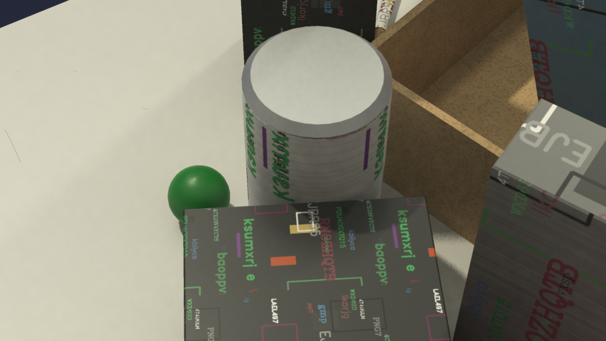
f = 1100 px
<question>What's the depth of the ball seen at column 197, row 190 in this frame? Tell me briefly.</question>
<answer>Maybe 553 millimeters.</answer>
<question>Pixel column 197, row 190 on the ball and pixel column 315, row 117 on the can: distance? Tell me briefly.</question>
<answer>112 millimeters</answer>
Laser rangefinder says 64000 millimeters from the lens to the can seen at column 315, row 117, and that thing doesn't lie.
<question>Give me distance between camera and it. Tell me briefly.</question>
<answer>Roughly 462 millimeters. The 64000 millimeters figure must have the wrong number or unit.</answer>
